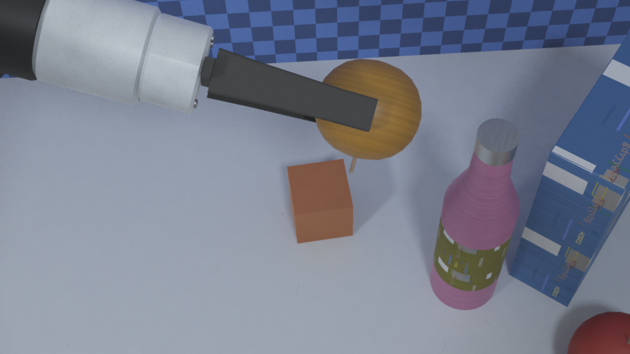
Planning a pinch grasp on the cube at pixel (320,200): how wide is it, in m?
Roughly 0.054 m.
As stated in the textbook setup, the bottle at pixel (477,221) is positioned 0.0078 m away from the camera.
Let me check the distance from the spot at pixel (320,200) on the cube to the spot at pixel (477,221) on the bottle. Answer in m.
Roughly 0.176 m.
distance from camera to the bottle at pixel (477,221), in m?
0.0078 m can't be right. It looks like about 0.698 m.
